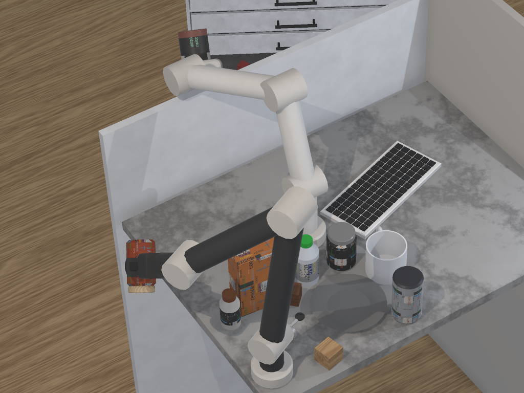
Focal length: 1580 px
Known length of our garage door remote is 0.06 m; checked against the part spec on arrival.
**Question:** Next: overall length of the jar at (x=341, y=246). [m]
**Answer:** 0.11

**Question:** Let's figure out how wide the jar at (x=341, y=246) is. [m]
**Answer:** 0.07

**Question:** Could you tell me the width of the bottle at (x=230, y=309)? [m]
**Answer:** 0.04

